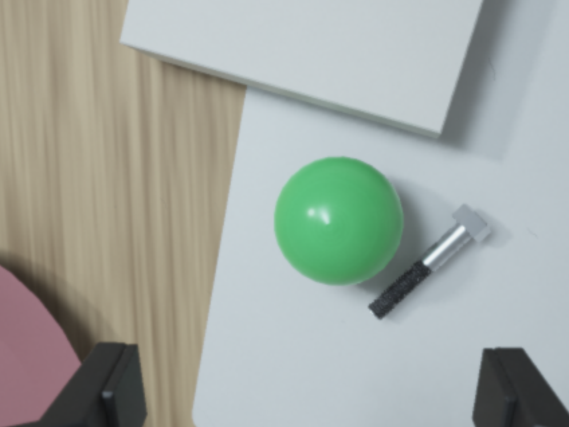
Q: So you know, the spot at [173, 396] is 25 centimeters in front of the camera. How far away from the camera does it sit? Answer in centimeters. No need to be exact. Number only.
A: 25
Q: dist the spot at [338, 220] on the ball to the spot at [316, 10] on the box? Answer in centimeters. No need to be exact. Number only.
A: 7
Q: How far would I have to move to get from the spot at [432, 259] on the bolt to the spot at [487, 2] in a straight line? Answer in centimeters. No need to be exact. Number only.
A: 10
